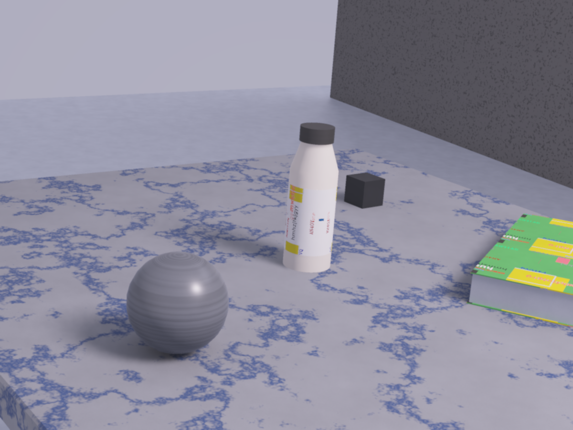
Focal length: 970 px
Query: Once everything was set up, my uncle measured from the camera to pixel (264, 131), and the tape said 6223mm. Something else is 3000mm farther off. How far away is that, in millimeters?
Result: 9223mm
